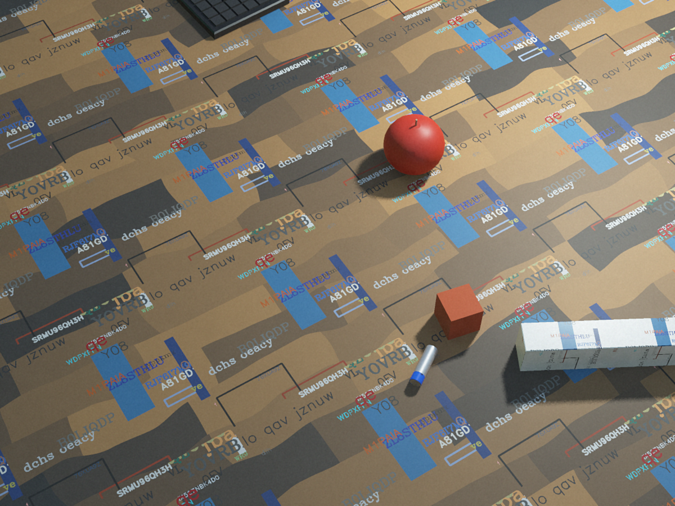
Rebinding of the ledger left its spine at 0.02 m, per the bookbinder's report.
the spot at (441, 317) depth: 1.31 m
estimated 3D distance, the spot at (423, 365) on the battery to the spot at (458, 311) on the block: 0.07 m
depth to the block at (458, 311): 1.28 m
